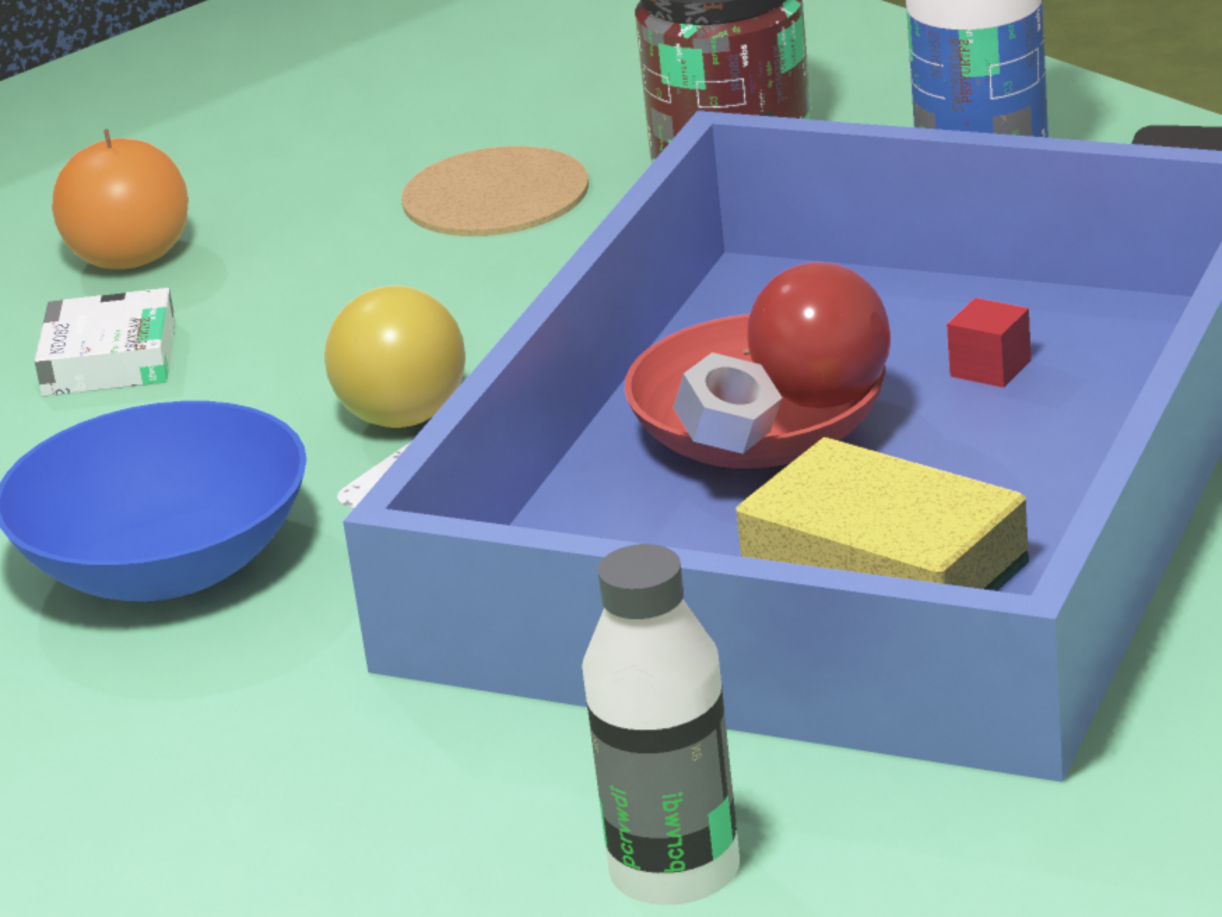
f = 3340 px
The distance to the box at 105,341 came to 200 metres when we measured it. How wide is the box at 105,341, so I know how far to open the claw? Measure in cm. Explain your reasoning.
200 metres can't be right, so I'll go by the picture.
Distance ~ 165.7 cm
Endpoints: (36, 350), (172, 334)
Apparent span = sqrt((172 - 36)**2 + (350 - 334)**2) = 137 px
True span = distance * apparent span / focal length = 165.7 * 137 / 3340 = 6.8 cm
